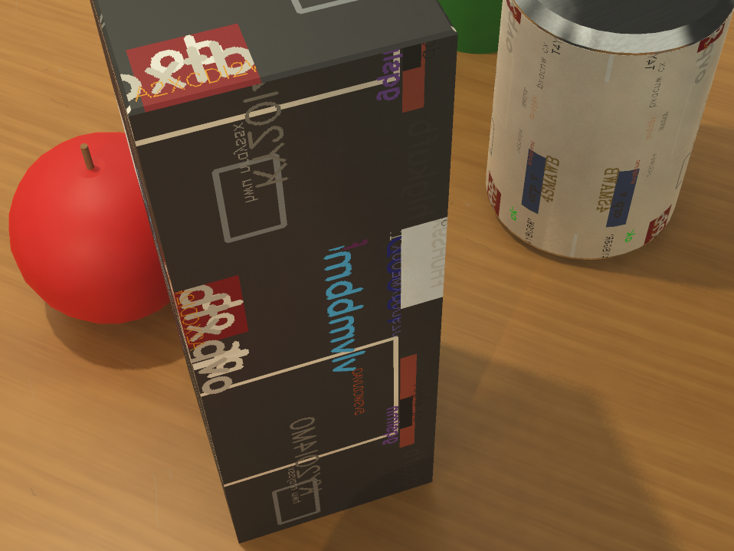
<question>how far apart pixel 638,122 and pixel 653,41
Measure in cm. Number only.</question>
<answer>3.2</answer>
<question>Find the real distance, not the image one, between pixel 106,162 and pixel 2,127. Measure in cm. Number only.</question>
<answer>12.3</answer>
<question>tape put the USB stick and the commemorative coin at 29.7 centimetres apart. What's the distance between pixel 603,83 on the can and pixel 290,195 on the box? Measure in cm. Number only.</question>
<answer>15.1</answer>
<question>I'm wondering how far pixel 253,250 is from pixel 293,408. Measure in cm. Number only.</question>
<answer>7.2</answer>
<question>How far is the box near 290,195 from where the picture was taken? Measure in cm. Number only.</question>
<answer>24.6</answer>
